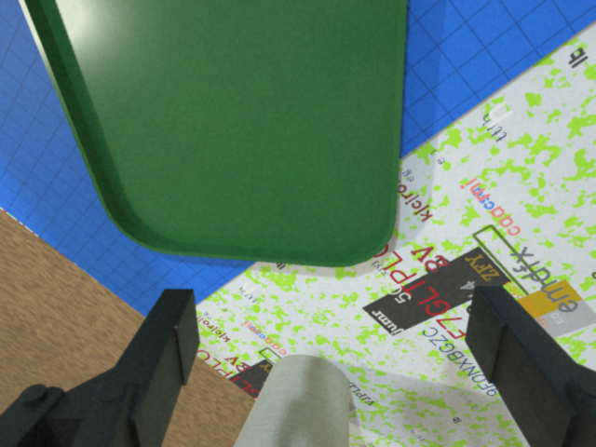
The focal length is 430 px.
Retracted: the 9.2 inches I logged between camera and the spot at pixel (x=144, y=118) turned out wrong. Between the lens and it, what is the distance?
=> 8.9 inches
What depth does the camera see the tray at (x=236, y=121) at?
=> 8.4 inches
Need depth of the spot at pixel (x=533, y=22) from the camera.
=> 6.5 inches
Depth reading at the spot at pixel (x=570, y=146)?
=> 7.5 inches
